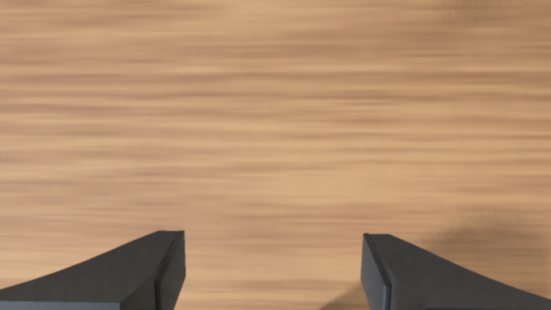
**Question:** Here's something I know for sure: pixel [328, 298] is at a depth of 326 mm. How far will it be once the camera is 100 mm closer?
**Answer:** 226 mm.

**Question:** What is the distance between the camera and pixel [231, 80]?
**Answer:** 294 mm.

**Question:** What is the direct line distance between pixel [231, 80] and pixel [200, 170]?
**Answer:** 58 mm.

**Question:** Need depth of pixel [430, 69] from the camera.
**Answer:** 285 mm.

